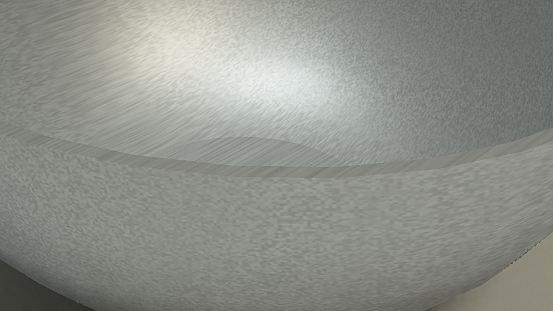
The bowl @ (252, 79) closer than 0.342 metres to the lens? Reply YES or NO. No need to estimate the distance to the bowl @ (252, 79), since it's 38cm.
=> NO.
